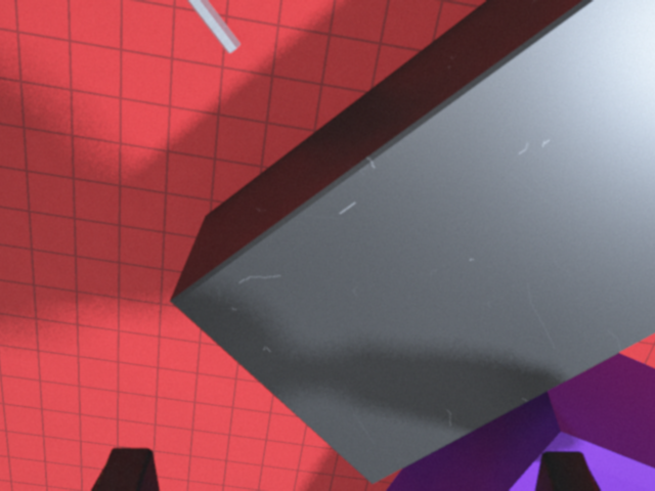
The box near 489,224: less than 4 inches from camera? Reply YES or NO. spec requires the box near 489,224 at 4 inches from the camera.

NO

